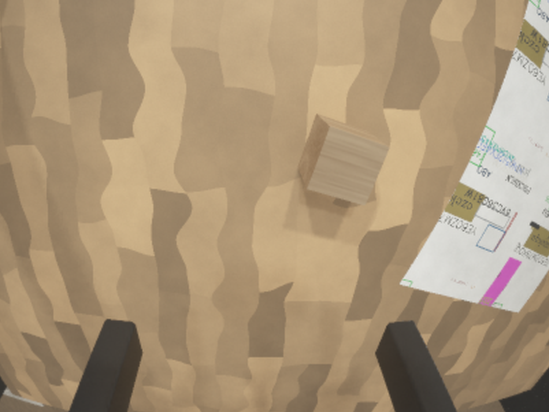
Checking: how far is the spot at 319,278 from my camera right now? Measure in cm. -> 28.6 centimetres
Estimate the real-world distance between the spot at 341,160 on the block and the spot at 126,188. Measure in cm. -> 15.6 centimetres
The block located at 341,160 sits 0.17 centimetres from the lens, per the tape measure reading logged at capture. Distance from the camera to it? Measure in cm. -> Roughly 19.8 centimetres. The 0.17 centimetres figure must have the wrong number or unit.
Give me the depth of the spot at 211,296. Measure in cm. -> 28.6 centimetres
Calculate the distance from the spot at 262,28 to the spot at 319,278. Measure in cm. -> 20.2 centimetres
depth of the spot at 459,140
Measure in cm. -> 24 centimetres
